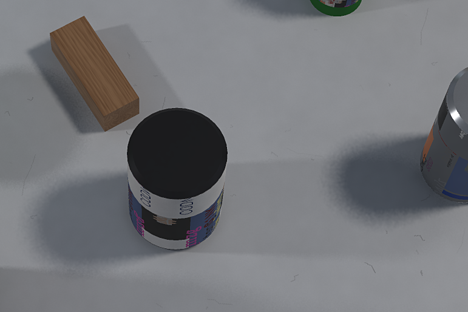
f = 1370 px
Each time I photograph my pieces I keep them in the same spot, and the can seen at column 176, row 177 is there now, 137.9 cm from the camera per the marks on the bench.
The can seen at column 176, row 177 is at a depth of 137.9 cm.
